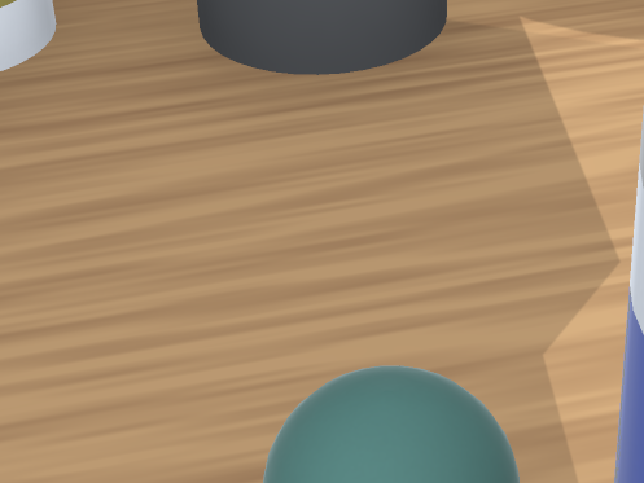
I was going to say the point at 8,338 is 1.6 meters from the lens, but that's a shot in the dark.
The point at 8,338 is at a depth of 0.28 meters.
